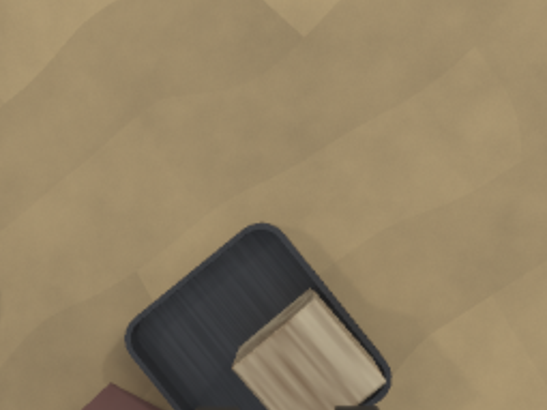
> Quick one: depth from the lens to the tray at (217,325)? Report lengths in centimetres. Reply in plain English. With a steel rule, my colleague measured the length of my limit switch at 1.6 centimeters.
That's 31.7 centimeters.
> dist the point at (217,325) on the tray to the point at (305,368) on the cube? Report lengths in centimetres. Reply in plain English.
About 6.4 centimeters.
